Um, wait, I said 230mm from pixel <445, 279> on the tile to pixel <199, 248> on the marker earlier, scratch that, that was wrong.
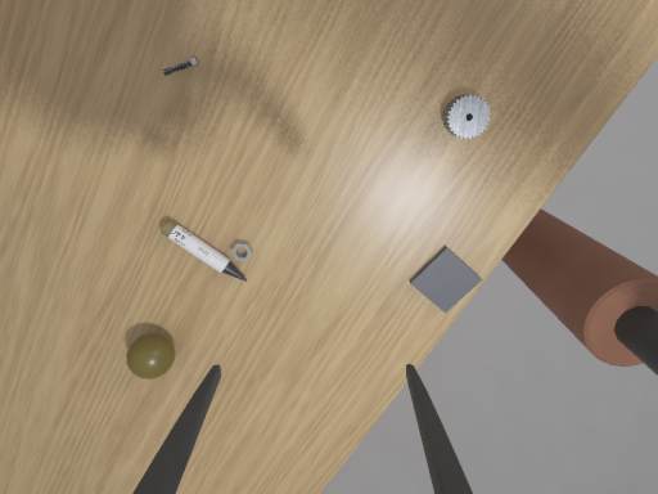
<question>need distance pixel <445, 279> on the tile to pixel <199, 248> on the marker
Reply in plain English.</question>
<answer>Looks like 219mm.</answer>
